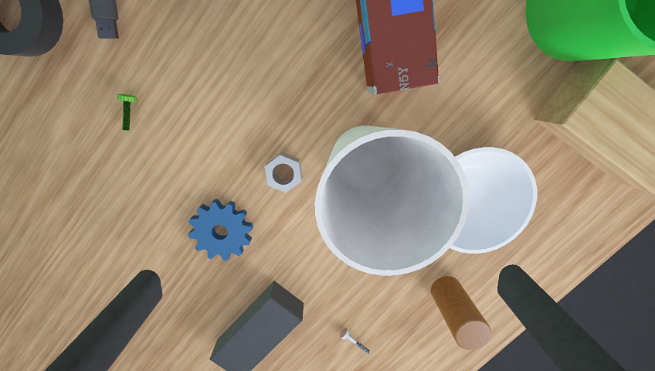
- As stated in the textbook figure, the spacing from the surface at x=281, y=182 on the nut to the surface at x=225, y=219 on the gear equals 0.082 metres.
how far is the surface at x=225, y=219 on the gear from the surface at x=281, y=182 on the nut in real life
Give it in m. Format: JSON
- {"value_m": 0.082}
